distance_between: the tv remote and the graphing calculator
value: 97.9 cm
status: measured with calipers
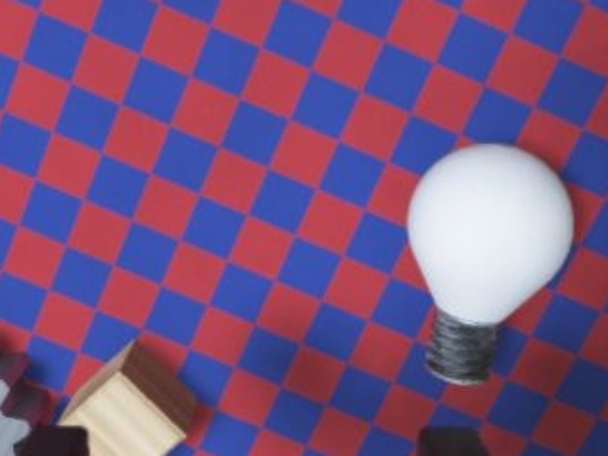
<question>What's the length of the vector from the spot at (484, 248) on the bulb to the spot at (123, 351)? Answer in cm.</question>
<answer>8.5 cm.</answer>
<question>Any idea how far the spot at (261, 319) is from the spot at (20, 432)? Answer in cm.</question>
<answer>5.8 cm.</answer>
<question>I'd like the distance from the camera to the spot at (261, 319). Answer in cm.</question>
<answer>19.8 cm.</answer>
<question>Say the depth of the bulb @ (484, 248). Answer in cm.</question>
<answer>16.1 cm.</answer>
